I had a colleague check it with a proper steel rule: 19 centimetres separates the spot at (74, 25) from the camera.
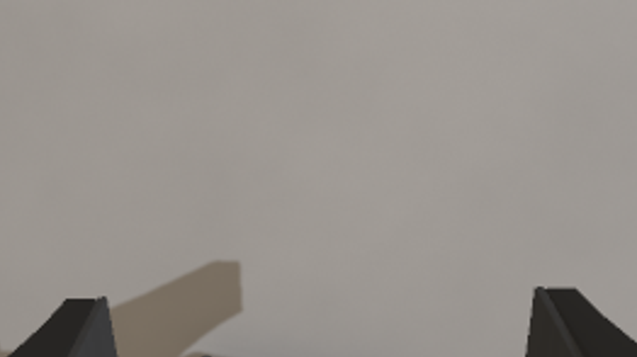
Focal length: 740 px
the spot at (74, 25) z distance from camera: 19 centimetres.
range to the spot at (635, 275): 22.2 centimetres.
